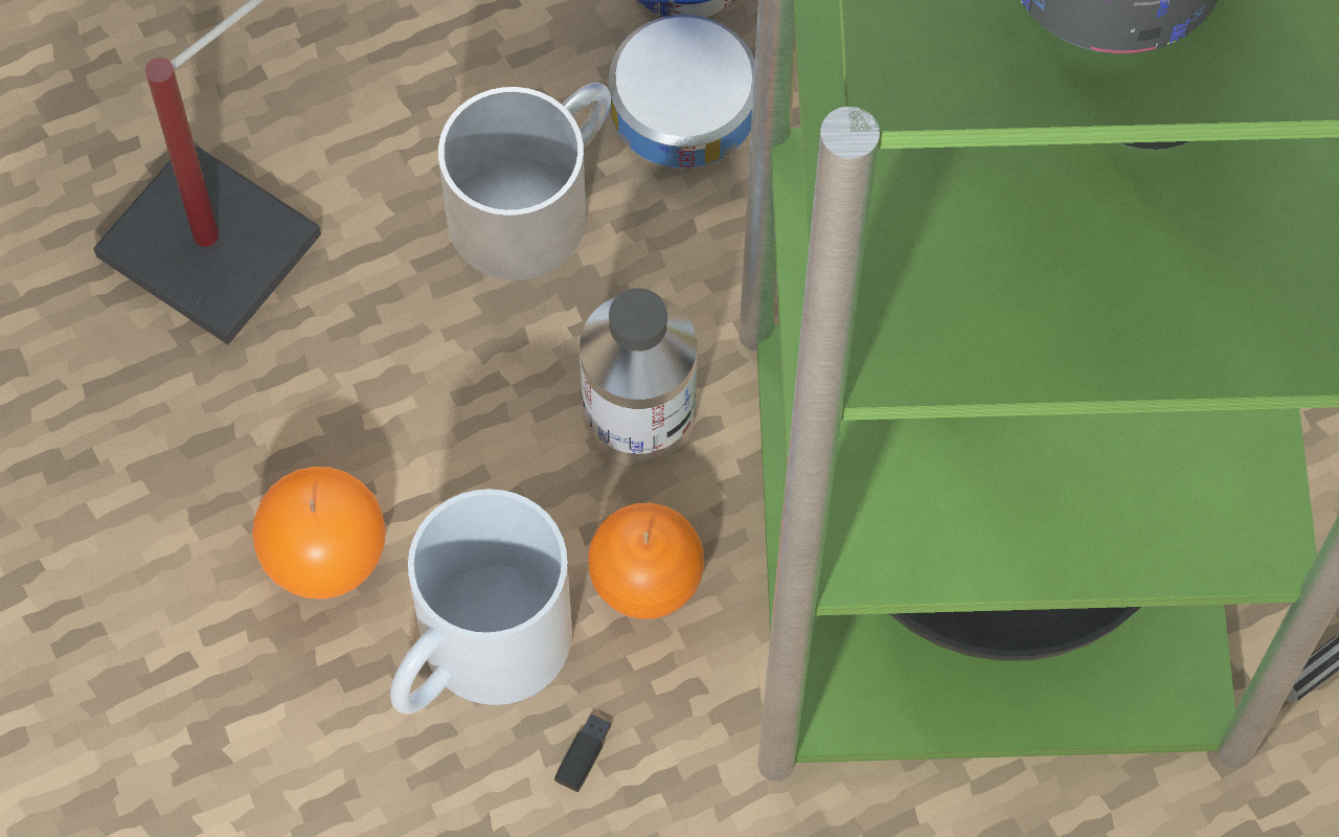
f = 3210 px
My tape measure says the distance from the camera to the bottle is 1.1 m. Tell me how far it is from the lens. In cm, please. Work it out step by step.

Distance = 110.0 cm (given)
There's nothing to calculate: the depth is 110.0 cm.
